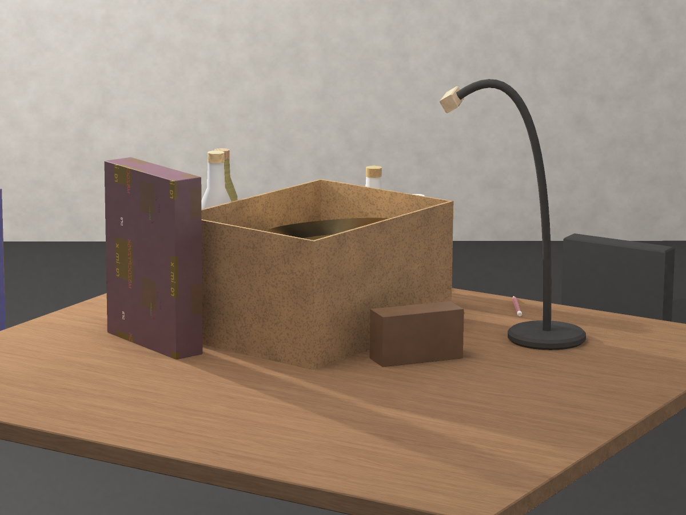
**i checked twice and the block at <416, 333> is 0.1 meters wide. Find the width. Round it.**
0.1 meters

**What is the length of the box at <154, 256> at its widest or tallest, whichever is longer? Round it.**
approx. 0.3 meters

